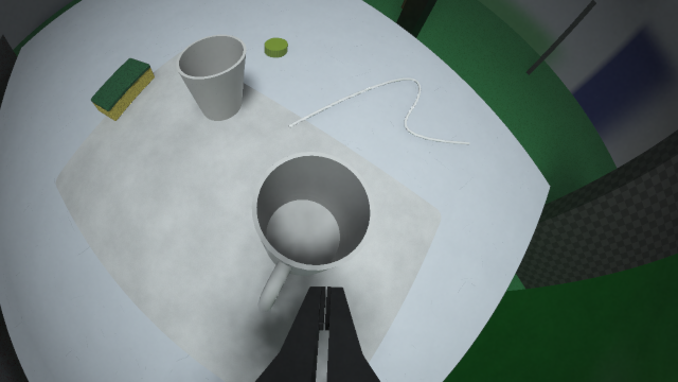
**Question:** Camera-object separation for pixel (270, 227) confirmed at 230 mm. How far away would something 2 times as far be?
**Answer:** That comes to 460 mm.

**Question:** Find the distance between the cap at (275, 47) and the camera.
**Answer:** The cap at (275, 47) sits 311 mm from the camera.

